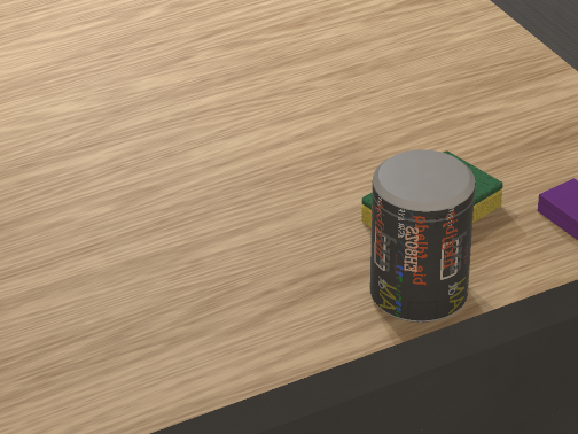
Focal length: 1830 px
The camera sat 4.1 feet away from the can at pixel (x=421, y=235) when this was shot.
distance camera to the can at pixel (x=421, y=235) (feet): 4.1
